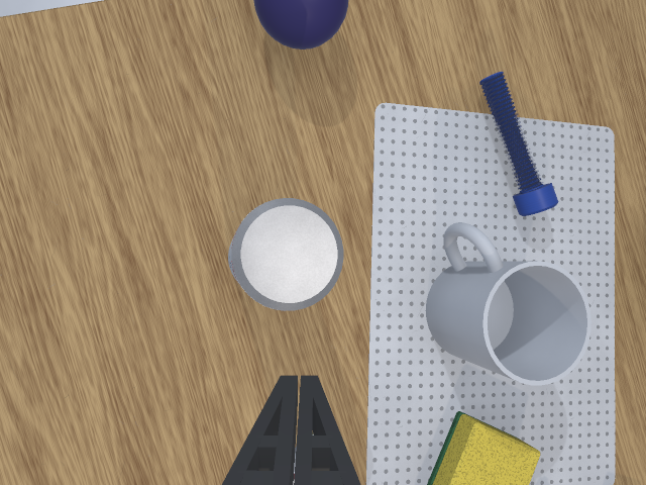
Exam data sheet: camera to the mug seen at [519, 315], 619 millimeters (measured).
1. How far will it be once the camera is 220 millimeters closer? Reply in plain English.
That comes to 399 millimeters.
